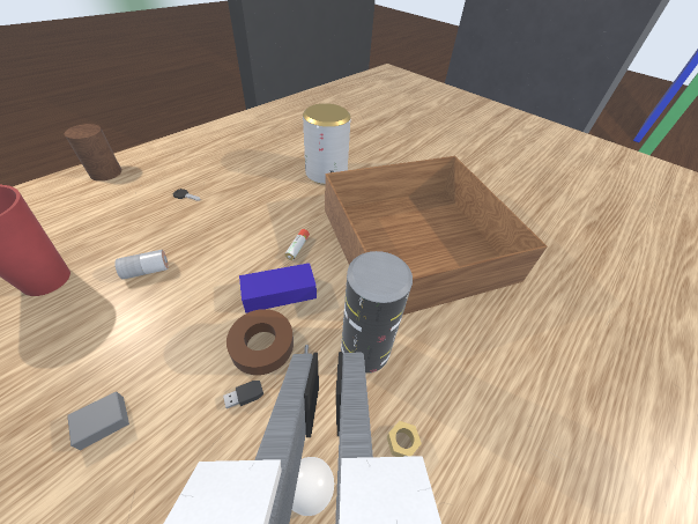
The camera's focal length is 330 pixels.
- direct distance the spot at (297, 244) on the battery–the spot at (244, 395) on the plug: 20 cm.
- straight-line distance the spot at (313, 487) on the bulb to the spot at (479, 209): 41 cm.
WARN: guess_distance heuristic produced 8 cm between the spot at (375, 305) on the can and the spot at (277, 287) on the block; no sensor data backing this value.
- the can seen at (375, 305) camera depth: 25 cm.
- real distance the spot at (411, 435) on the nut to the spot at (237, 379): 18 cm.
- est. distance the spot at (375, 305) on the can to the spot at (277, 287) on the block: 16 cm.
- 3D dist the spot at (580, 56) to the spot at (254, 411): 141 cm.
